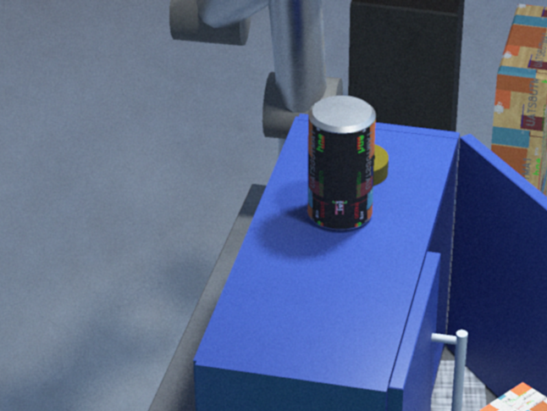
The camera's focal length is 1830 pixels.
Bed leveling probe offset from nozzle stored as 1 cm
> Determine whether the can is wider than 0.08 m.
No.
